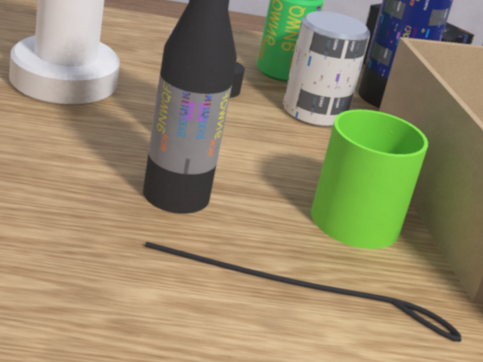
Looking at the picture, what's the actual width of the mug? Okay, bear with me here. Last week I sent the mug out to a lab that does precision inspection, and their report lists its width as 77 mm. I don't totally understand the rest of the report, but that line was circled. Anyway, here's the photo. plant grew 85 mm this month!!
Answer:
77 mm
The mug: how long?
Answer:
~121 mm
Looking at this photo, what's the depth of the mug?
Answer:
~650 mm
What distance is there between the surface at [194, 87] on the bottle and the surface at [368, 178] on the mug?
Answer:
~160 mm
